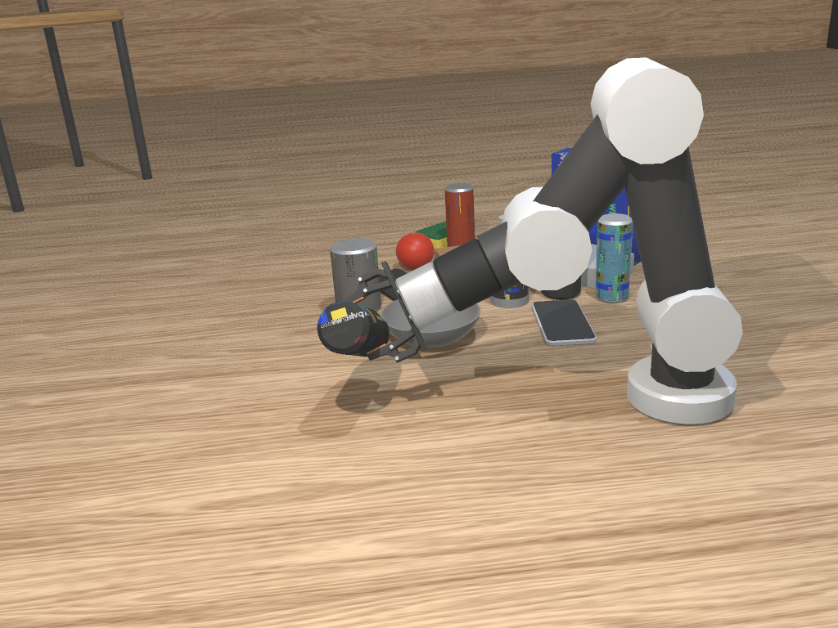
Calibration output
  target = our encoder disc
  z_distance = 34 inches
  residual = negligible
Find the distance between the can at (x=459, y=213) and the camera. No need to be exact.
It's about 57 inches away.
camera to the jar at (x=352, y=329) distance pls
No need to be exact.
Somewhere near 35 inches.
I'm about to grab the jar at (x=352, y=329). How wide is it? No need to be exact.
2 inches, roughly.
